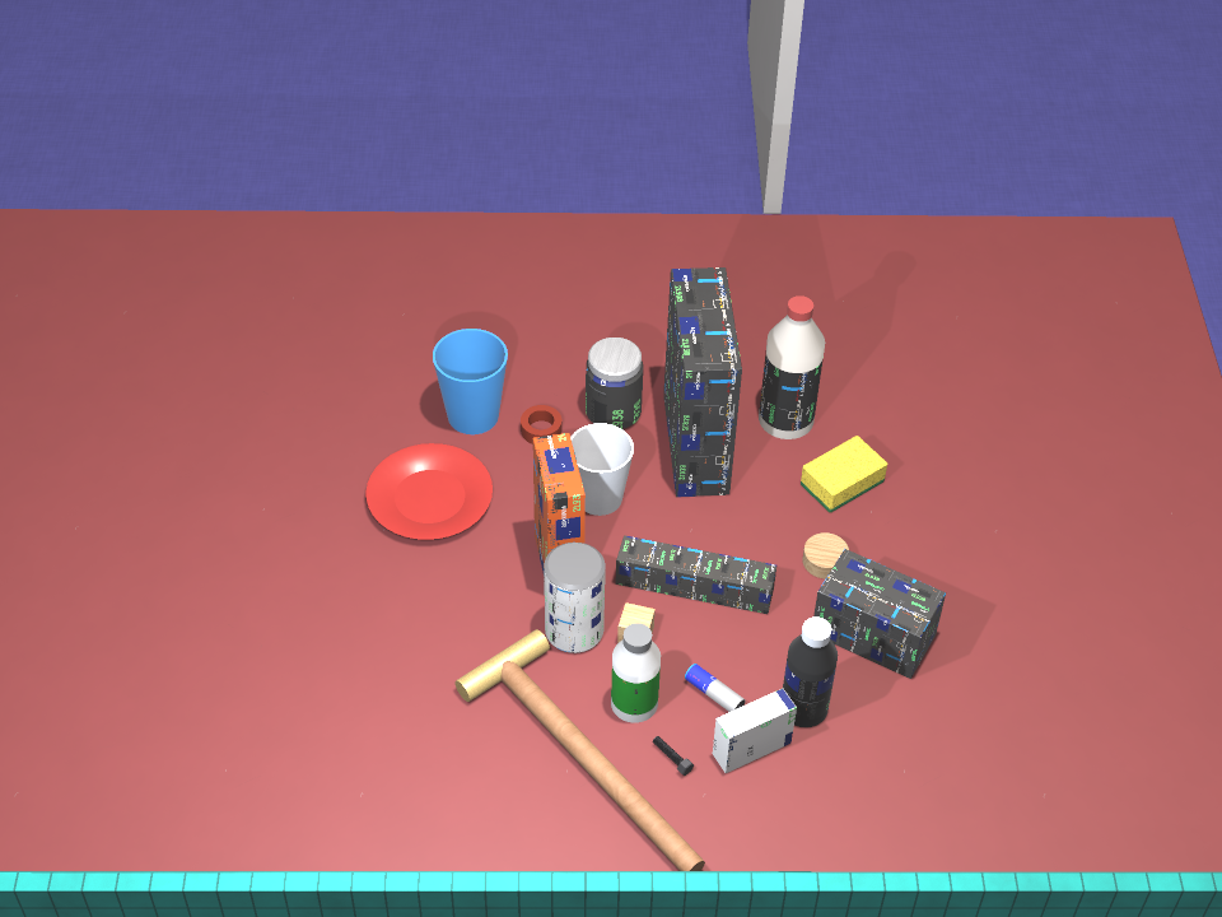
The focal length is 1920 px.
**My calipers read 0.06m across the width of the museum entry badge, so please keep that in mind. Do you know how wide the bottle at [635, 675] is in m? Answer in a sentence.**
The physical width of the bottle at [635, 675] comes out to 0.05m.

